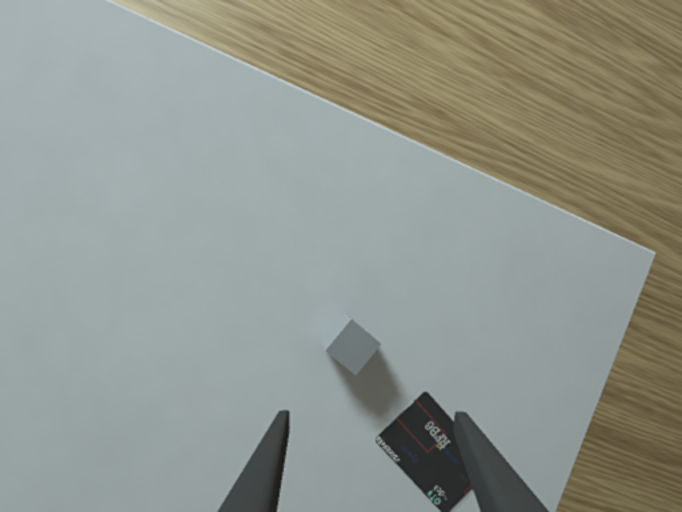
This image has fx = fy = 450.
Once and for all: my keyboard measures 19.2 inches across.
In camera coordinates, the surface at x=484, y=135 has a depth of 42 inches.
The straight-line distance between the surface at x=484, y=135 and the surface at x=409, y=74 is 8.9 inches.
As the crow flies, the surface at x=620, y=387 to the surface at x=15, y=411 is 50.7 inches.
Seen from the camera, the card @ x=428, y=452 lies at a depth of 13.6 inches.
